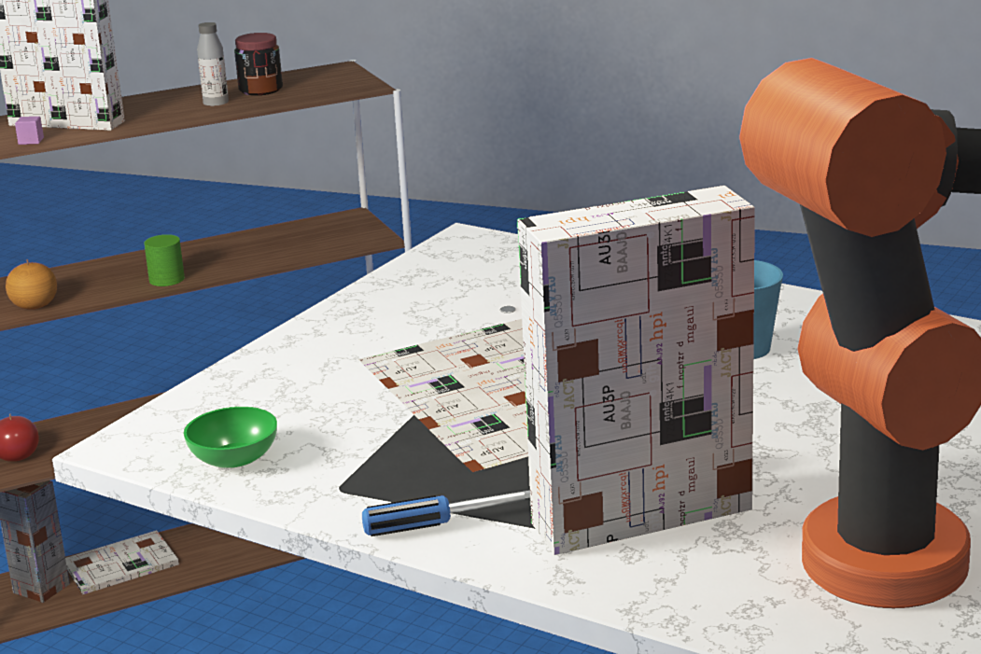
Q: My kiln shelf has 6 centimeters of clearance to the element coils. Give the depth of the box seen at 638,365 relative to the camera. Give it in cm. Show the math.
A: True span ≈ 30.3 cm
Edge pixels: (635, 200), (651, 532)
Span in pixels = √((651 − 635)² + (532 − 200)²) = 332 px
Focal length ≈ 1750 px
Depth = focal length × true span ÷ span in pixels = 1750 × 30.3 ÷ 332 = 159.7 cm
